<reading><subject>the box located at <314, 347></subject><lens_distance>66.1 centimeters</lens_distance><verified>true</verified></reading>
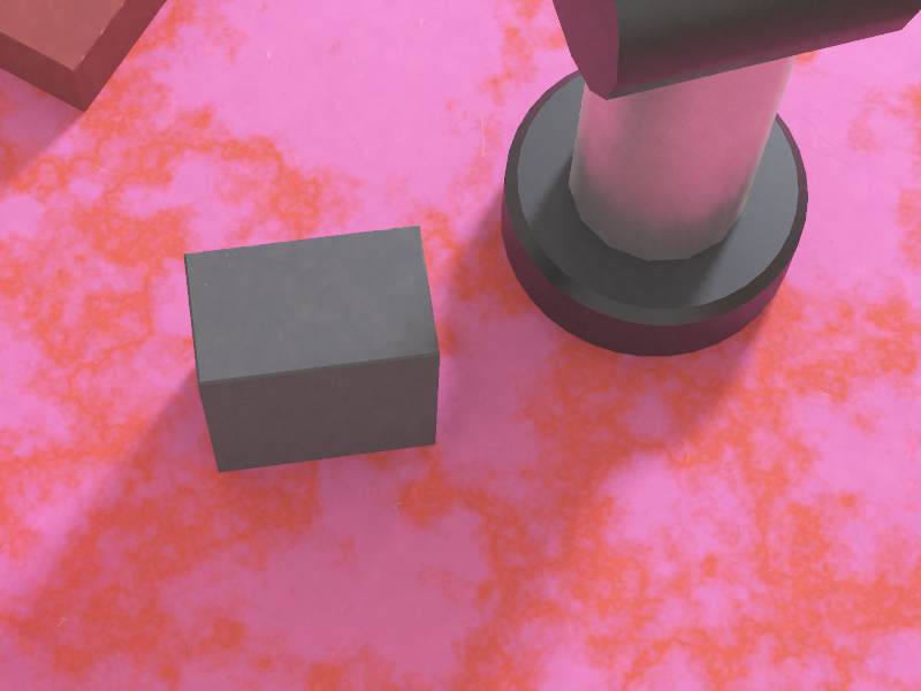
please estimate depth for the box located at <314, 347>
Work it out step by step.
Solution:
Depth = 66.1 cm (as stated)
There's nothing to calculate: the depth is 66.1 cm.
